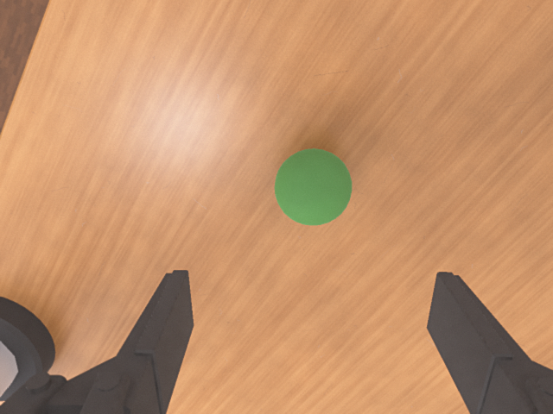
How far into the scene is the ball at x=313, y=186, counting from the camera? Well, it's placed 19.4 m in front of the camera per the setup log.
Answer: That 19.4 m doesn't fit this picture. I'd estimate 19.4 centimetres.
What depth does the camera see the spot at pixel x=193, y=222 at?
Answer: 25.2 centimetres
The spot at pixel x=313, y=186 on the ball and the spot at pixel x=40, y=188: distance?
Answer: 17.7 centimetres
